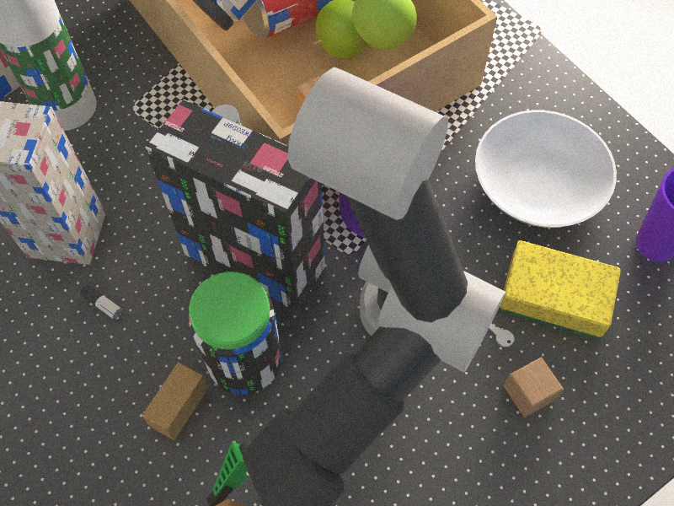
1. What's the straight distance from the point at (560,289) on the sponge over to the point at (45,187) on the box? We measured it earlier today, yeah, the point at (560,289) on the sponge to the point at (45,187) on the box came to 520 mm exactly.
520 mm
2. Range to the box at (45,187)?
approximately 742 mm
